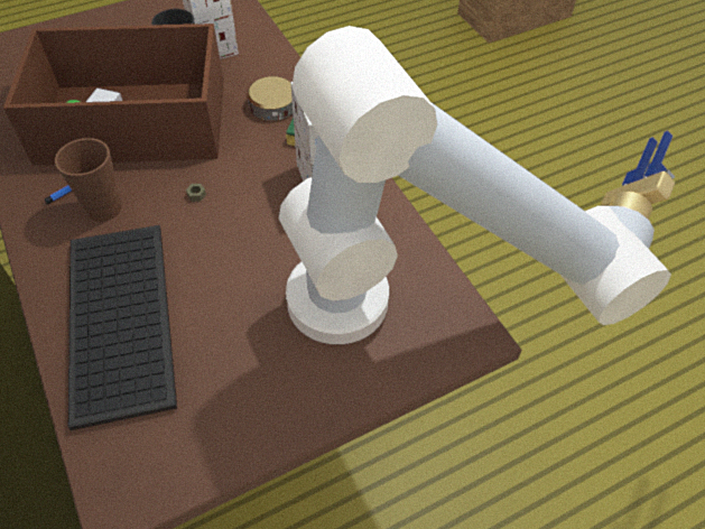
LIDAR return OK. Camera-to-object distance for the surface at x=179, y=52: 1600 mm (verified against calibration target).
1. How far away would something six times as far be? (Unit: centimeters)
960 centimeters.
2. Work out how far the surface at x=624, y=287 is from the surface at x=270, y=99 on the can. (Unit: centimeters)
89 centimeters.
